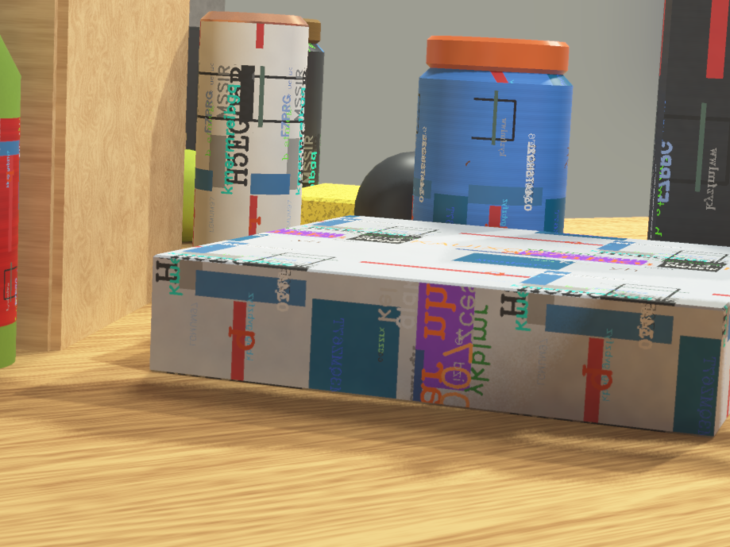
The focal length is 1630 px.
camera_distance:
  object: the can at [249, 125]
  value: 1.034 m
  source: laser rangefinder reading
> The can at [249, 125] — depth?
1.034 m
